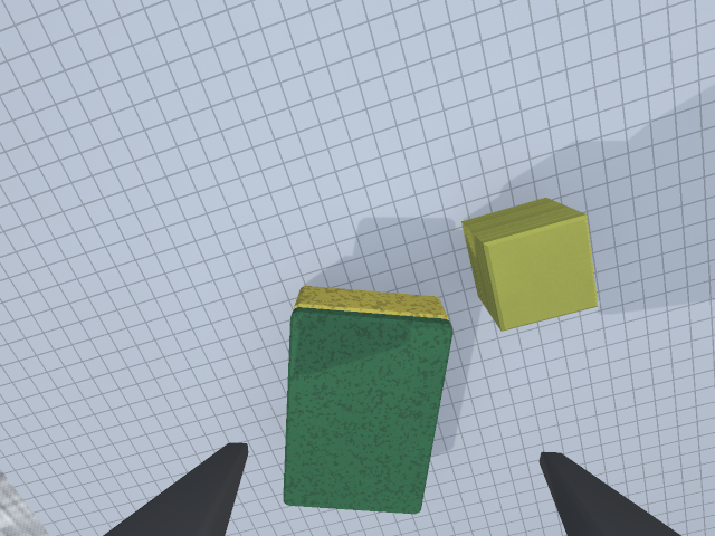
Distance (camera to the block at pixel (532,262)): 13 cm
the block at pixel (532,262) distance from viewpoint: 13 cm.
